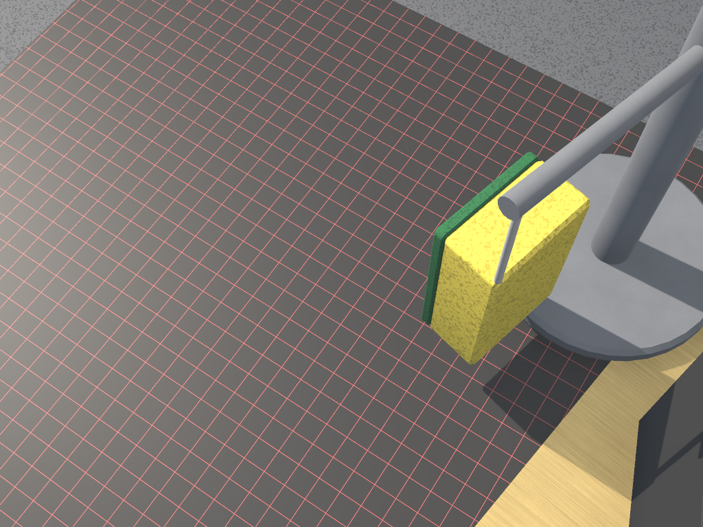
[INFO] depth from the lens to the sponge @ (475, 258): 39.7cm.
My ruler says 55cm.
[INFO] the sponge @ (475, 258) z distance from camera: 55cm.
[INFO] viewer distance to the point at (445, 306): 62.6cm.
